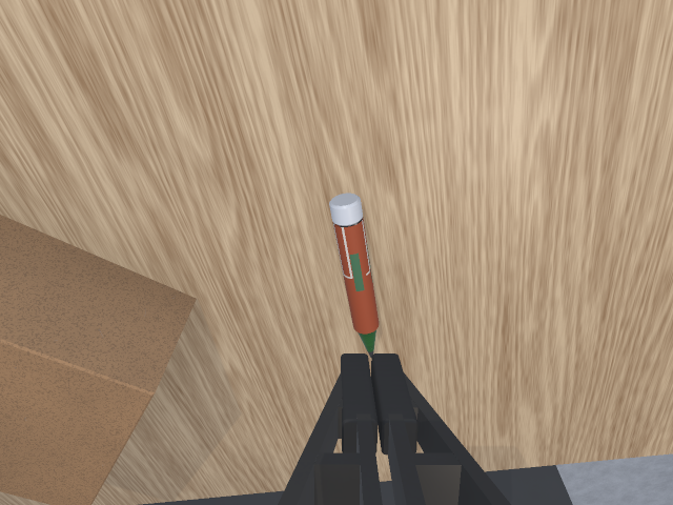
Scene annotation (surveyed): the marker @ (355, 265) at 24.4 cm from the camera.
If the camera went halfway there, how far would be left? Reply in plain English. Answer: Going by the figure you gave, it's 12.2 cm.
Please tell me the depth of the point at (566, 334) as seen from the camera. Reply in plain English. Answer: The camera is 29.5 cm from the point at (566, 334).
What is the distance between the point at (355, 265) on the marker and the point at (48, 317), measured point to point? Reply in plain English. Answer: I get 16.2 cm.
